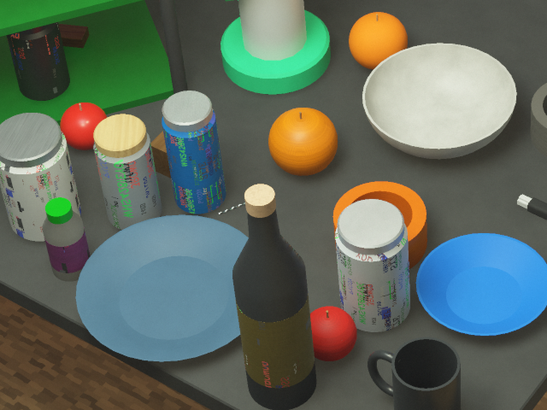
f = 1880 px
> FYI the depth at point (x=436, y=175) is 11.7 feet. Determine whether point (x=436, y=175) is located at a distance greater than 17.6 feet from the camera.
no
